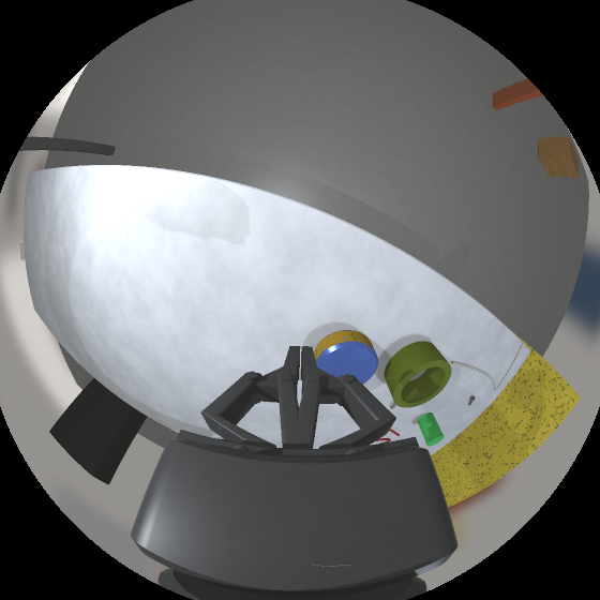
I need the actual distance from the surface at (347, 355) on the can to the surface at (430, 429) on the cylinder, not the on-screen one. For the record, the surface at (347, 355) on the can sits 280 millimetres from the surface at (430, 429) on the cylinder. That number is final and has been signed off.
280 millimetres
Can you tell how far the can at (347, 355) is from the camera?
199 millimetres
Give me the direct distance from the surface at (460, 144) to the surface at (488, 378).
1314 millimetres
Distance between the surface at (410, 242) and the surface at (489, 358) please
839 millimetres
